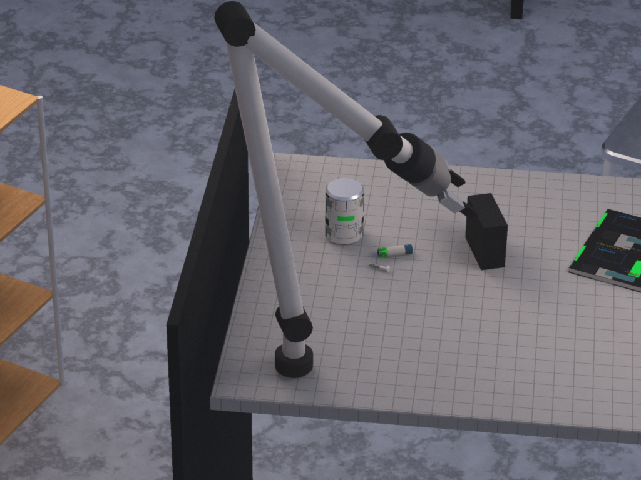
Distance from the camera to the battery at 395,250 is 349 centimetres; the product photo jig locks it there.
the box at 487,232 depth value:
343 centimetres
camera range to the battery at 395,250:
349 centimetres
